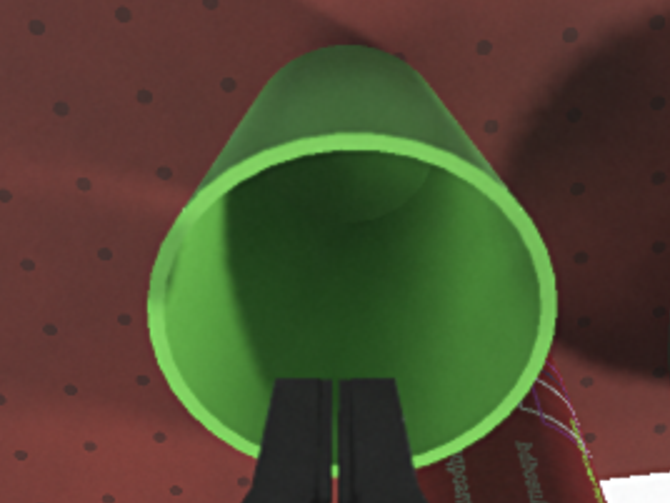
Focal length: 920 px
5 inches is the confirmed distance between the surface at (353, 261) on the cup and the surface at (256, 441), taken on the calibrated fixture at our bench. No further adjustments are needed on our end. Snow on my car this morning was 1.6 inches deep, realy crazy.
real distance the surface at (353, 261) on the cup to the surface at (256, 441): 5 inches.
